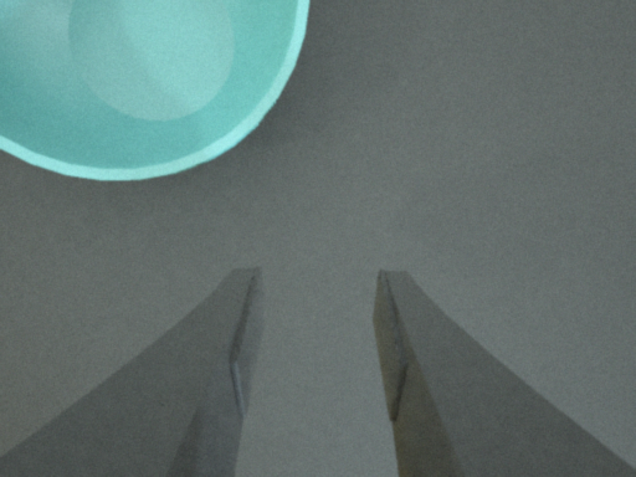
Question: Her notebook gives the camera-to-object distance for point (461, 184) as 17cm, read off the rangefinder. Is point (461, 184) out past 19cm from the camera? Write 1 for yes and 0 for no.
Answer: 0

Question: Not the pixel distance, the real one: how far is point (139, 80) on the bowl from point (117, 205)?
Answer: 5cm

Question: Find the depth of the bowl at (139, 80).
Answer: 15cm

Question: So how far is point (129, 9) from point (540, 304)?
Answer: 24cm

